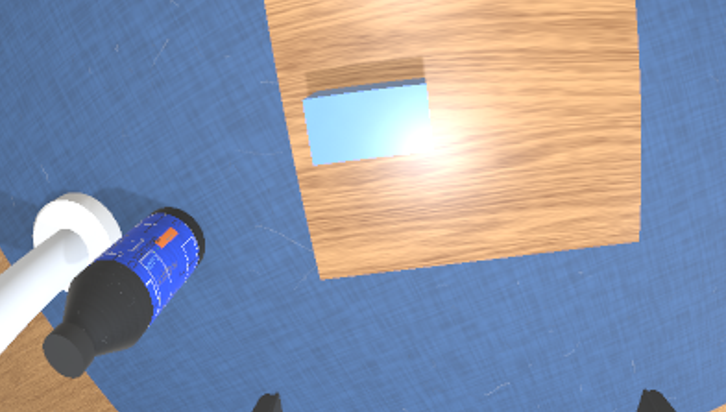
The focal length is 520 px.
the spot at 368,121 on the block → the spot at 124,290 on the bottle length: 18.1 centimetres.
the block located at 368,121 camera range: 31.5 centimetres.
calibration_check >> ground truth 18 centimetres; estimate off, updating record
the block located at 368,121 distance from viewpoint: 18 centimetres.
